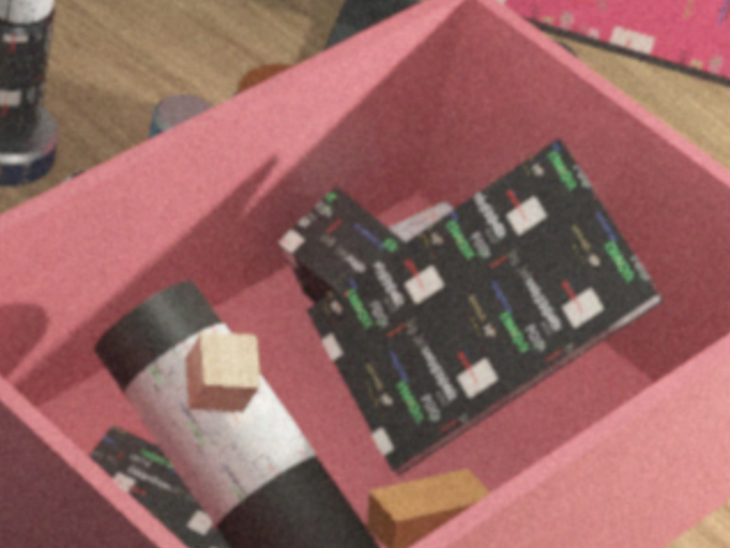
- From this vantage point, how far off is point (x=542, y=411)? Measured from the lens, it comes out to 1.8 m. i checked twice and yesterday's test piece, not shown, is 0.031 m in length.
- 1.8 m.
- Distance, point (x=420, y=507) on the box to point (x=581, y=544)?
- 0.1 m.
